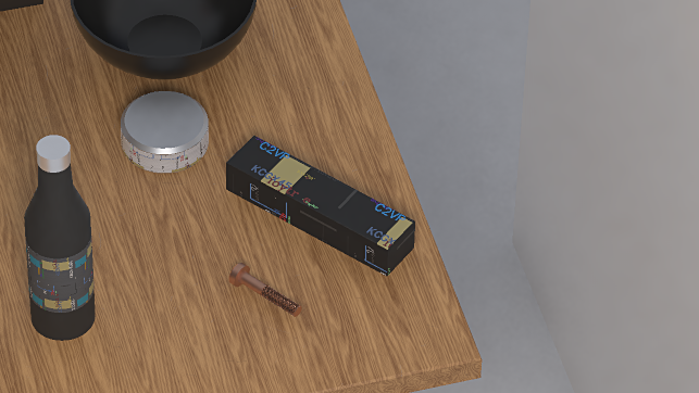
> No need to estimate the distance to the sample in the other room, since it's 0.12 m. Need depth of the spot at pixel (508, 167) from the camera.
4.6 m
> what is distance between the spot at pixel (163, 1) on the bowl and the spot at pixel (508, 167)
0.92 m
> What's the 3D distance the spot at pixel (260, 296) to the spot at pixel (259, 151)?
0.16 m
